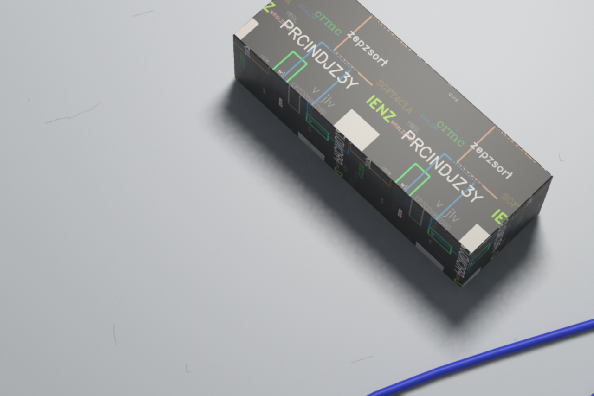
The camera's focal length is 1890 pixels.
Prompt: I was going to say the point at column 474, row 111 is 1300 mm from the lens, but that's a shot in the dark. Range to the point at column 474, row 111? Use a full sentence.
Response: The distance between the lens and the point at column 474, row 111 is 1158 mm.

